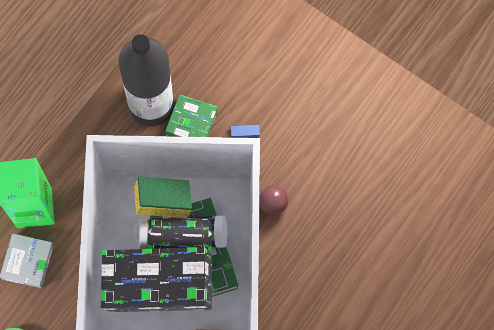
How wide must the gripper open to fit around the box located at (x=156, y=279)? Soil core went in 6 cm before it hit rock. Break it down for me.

Depth ~ 192.4 cm
Edges: (155, 248), (157, 310)
Apparent size = sqrt((157 - 155)**2 + (310 - 248)**2) = 62 px
Focal length ~ 1160 px
Actual size = depth * apparent size / focal length = 192.4 * 62 / 1160 = 10.3 cm
